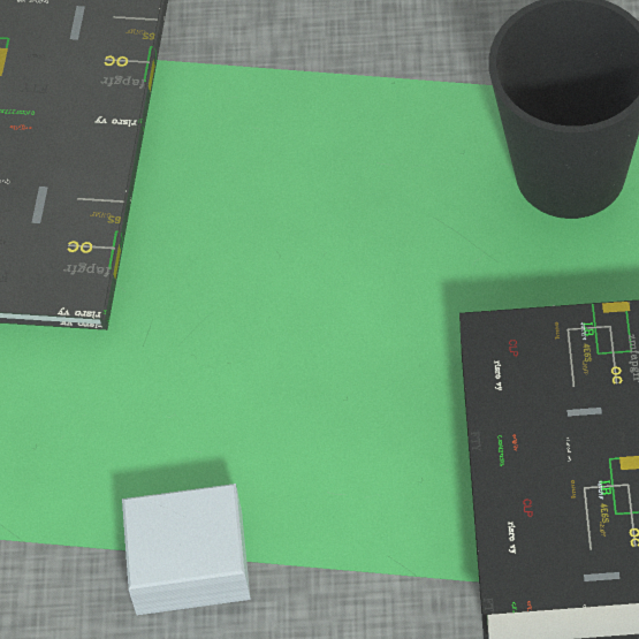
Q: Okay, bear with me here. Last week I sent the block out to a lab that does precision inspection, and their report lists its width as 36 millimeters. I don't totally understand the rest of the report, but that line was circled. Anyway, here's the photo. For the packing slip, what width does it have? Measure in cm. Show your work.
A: True span ≈ 3.6 cm (given)
No estimate is needed, so the answer is 3.6 cm.
